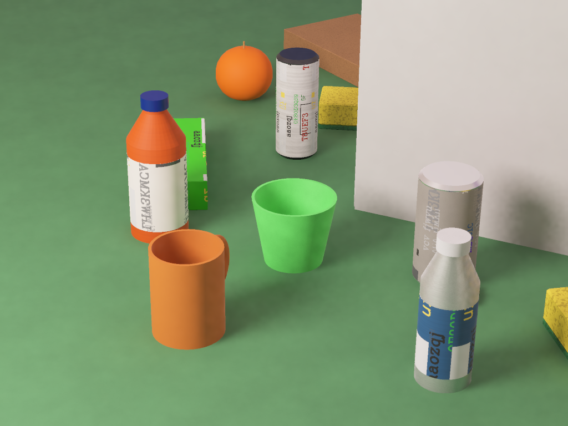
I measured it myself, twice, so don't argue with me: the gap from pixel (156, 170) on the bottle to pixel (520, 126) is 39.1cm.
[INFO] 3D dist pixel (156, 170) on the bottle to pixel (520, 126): 39.1cm
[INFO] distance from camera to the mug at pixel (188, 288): 115.5cm
